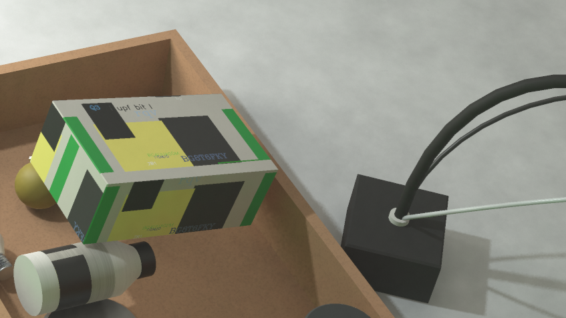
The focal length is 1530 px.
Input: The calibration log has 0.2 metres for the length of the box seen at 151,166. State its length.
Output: 0.2 metres
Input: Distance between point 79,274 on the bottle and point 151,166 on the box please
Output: about 0.11 metres
